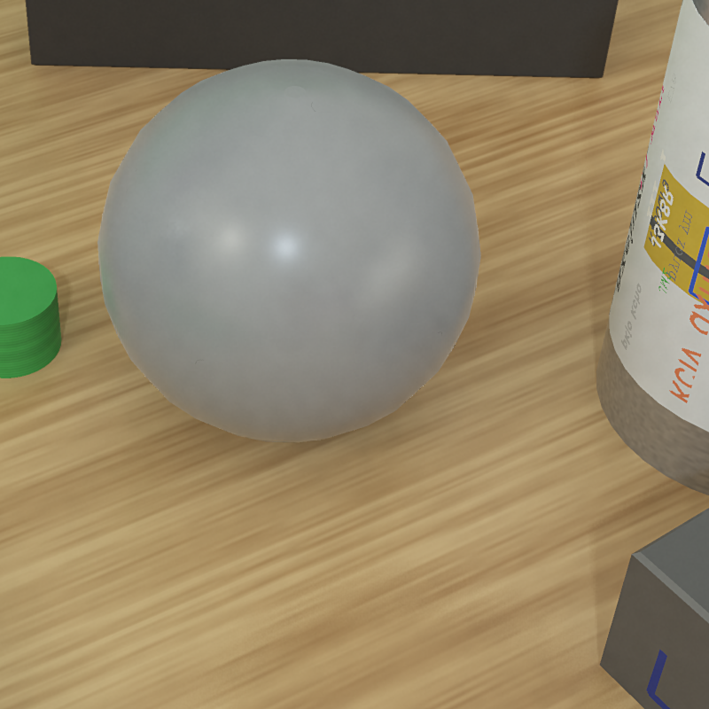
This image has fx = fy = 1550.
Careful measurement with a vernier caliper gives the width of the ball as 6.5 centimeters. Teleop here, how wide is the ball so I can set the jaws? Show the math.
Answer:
Real size ≈ 6.5 cm (from the question)
So the width is 6.5 cm.
